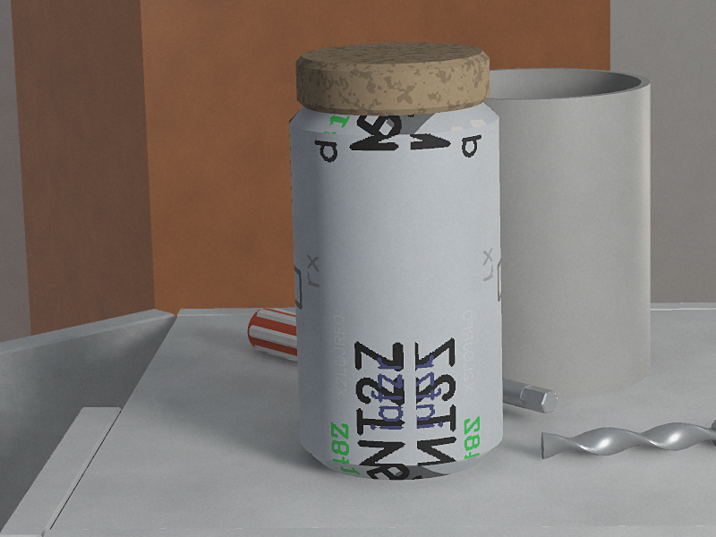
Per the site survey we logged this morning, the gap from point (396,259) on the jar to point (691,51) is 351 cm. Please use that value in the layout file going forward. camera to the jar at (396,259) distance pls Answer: 72.7 cm
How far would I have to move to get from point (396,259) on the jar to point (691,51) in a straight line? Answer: 351 cm
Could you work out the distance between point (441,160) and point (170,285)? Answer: 214.2 cm
